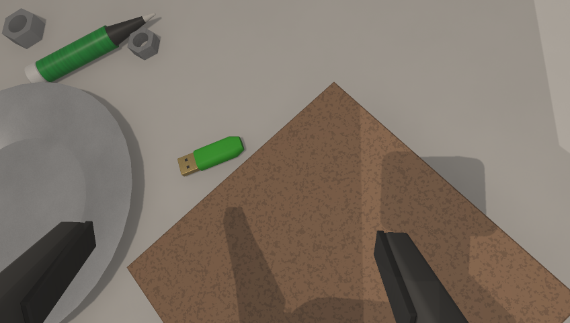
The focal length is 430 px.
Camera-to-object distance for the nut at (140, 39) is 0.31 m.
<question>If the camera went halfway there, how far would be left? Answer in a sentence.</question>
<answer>It works out to 0.155 m.</answer>
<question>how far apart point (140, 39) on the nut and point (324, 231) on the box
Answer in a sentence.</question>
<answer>The Euclidean distance from point (140, 39) on the nut to point (324, 231) on the box measures 0.202 m.</answer>
